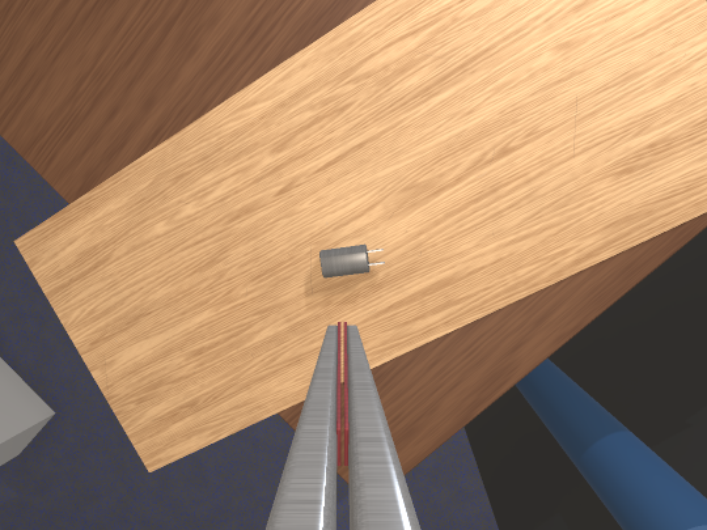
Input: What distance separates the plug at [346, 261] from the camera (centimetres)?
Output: About 37.6 cm.
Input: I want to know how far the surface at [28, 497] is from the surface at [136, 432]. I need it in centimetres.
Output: About 145.3 cm.
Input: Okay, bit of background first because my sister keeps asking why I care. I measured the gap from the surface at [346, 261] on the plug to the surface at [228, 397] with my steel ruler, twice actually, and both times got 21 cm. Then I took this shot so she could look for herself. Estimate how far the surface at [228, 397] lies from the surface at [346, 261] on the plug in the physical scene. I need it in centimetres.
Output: 21 cm.
